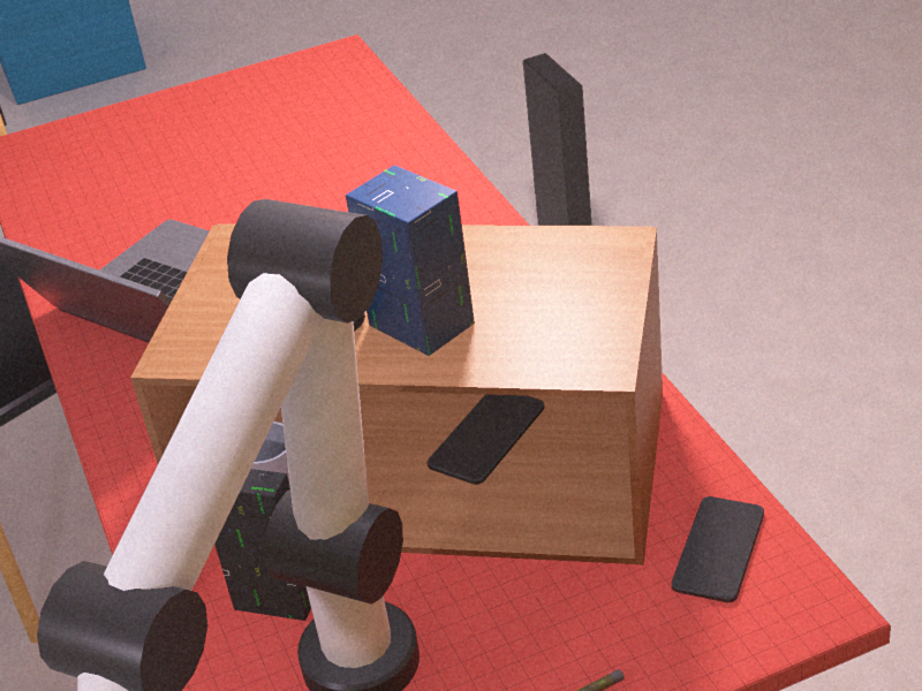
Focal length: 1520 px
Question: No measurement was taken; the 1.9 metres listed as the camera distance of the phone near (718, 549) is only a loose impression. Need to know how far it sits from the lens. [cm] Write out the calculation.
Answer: Real size: about 6.9 cm
Endpoints: (687, 538), (749, 559)
Size in the image = sqrt((749 - 687)^2 + (559 - 538)^2) = 65 px
Depth = focal length * real size / size in the image = 1520 * 6.9 / 65 = 161.4 cm
